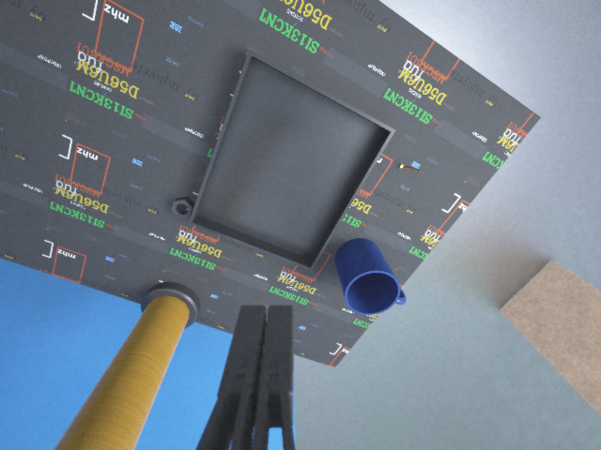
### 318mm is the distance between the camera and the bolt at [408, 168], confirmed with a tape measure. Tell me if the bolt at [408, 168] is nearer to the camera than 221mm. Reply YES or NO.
NO

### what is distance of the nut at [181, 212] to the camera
That's 327mm.

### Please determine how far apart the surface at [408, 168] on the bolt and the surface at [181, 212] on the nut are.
It comes to 267mm.

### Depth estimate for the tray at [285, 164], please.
That's 312mm.

